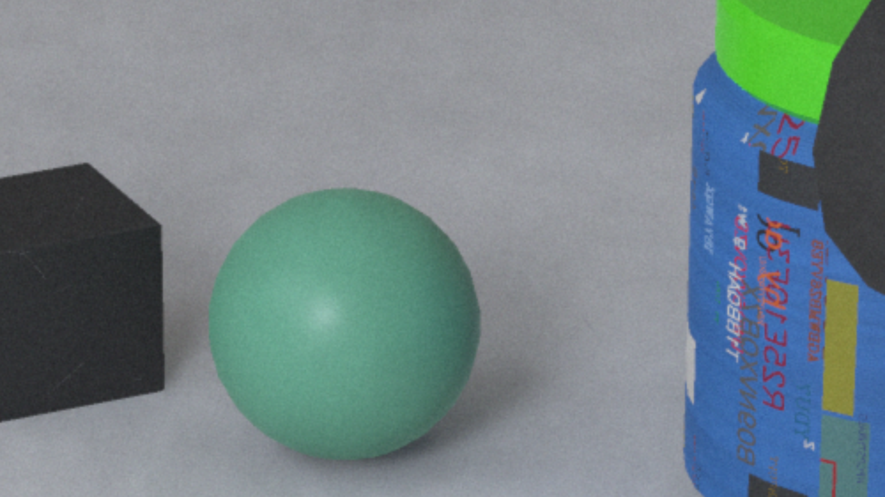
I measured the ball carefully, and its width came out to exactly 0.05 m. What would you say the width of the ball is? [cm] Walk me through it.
Real size ≈ 5.0 cm (your figure)
So the width is 5.0 cm.
